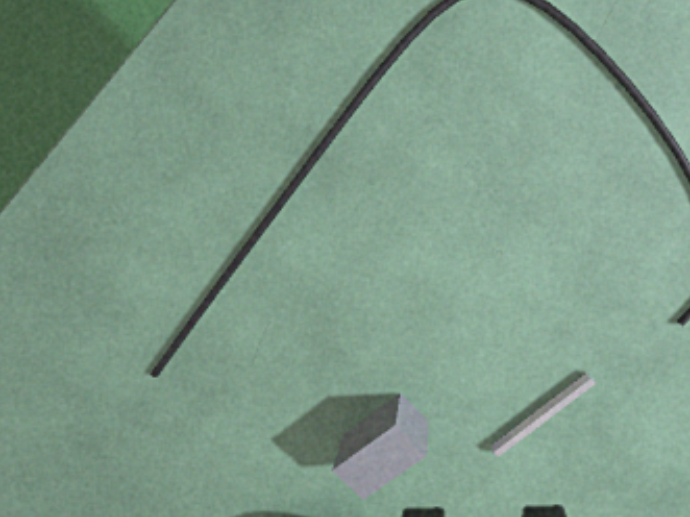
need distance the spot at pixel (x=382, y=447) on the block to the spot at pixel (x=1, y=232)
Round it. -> 26 centimetres.
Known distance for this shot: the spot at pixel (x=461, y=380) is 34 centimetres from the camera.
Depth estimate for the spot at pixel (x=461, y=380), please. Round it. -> 34 centimetres.
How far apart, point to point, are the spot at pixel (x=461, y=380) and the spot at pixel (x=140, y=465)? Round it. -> 24 centimetres.
